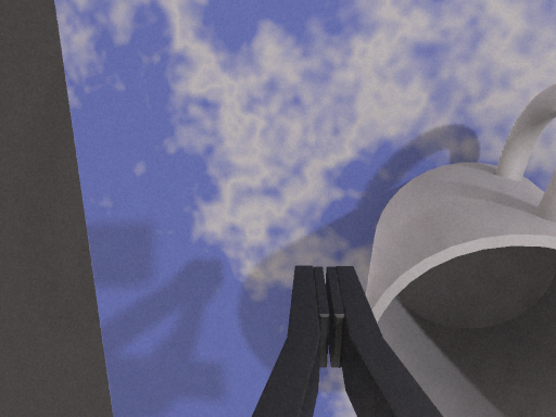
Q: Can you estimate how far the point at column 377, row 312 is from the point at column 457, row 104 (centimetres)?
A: 11.5 centimeters
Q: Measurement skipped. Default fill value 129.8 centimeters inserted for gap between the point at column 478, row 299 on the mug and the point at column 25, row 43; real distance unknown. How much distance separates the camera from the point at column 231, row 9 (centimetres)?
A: 21.1 centimeters
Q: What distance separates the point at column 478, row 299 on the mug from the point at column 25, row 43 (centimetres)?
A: 141.7 centimeters
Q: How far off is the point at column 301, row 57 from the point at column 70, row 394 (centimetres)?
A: 173.4 centimeters
